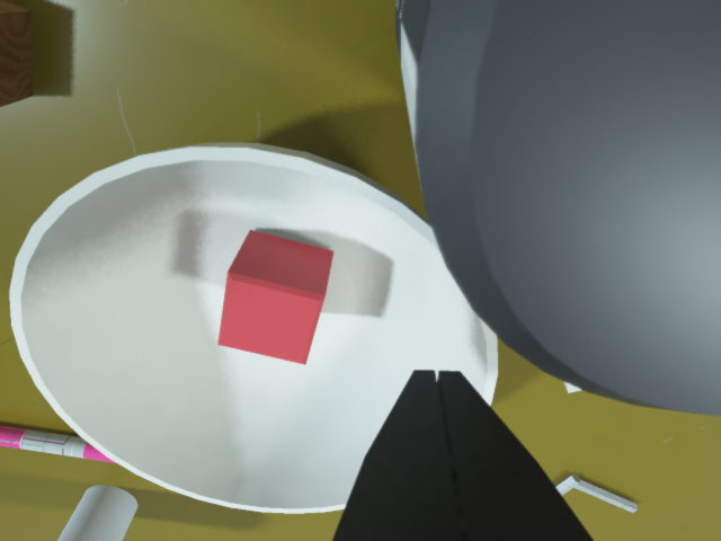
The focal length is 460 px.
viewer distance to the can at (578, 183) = 0.038 metres.
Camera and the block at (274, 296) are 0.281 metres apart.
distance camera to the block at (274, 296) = 0.281 metres.
